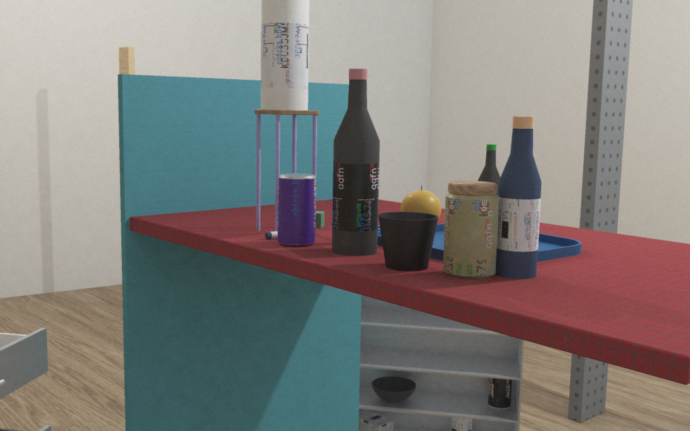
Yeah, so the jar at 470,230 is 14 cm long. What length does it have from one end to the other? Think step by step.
True size ≈ 14.0 cm (as stated)
There's nothing to calculate: the length is 14.0 cm.
